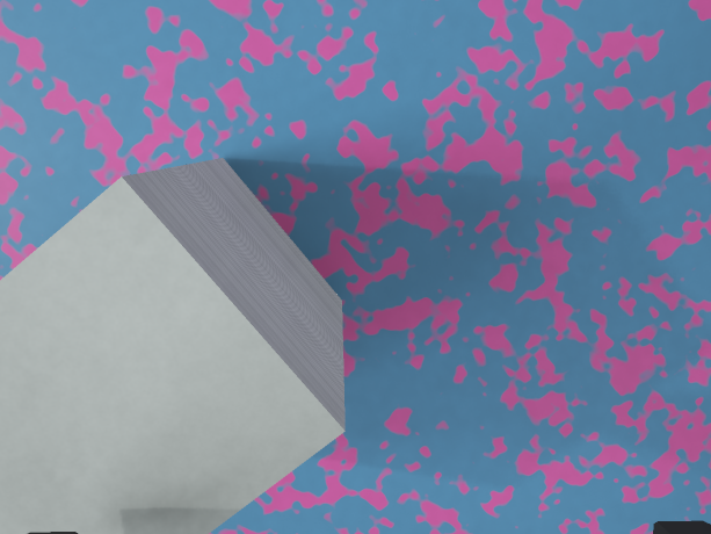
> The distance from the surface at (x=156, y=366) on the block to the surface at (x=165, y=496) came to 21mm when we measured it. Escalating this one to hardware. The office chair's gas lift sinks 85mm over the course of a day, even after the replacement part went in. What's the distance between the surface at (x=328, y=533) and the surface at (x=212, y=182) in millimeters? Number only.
111
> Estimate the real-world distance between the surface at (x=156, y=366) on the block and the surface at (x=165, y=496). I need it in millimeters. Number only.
21
